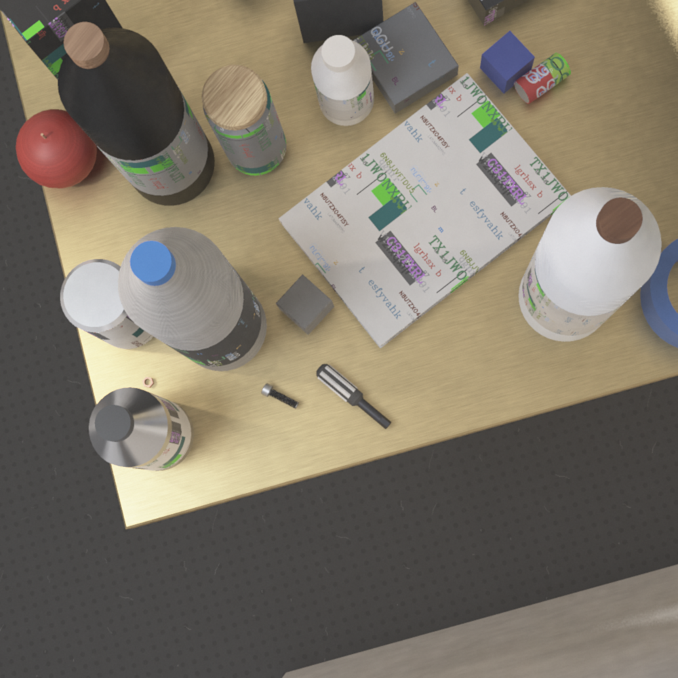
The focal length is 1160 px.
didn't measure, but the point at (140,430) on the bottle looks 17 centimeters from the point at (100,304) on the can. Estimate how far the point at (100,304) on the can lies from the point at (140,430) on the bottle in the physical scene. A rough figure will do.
around 12 centimeters
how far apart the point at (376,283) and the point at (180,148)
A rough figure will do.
around 23 centimeters
